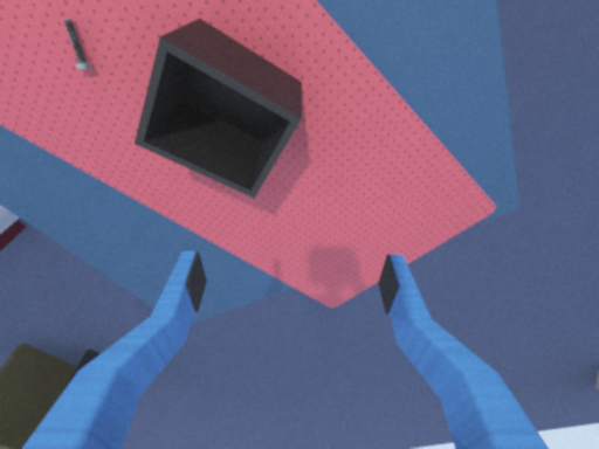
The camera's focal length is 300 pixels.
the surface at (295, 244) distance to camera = 386 mm
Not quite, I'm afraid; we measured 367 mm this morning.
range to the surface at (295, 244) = 367 mm
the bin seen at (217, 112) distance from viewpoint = 261 mm
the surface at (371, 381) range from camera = 2320 mm
